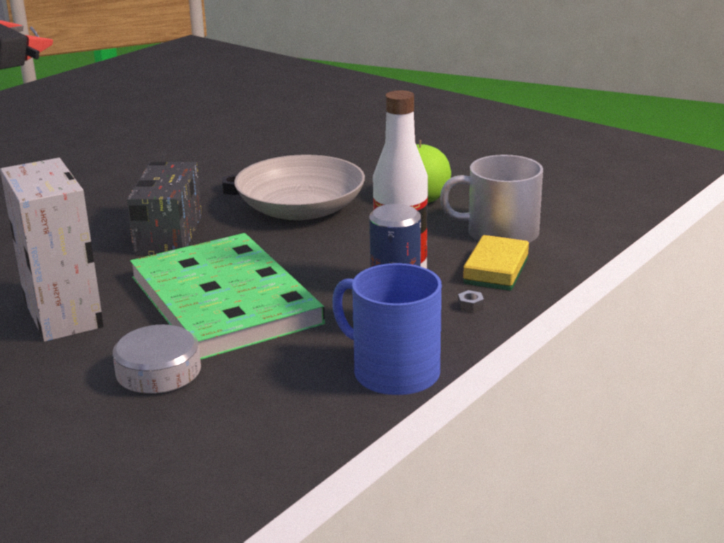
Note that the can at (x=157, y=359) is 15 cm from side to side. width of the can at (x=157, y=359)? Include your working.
True span = 15.0 cm (as stated)
Answer: 15.0 cm
